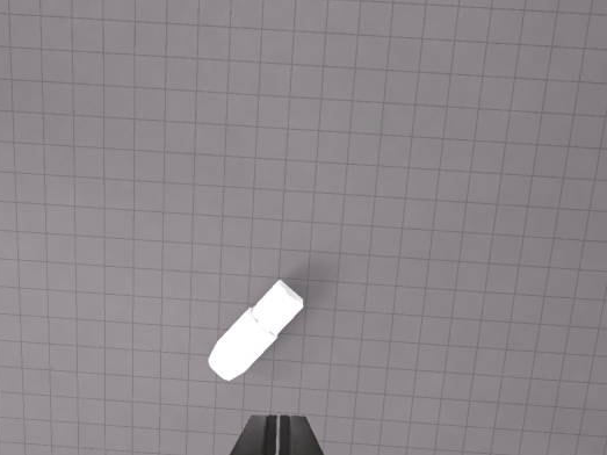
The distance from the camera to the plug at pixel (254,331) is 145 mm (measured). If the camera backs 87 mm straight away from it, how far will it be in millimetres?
That would be 232 mm.
